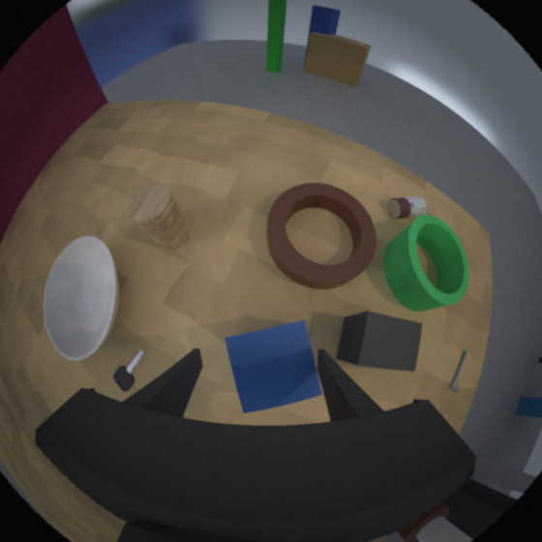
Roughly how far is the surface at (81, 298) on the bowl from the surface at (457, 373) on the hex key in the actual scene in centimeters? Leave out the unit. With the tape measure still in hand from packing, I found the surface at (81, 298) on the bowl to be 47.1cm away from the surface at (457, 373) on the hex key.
47.1
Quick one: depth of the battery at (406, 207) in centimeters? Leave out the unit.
20.4
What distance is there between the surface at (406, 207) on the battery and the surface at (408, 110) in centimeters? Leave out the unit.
266.1
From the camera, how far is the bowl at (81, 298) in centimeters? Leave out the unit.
17.8
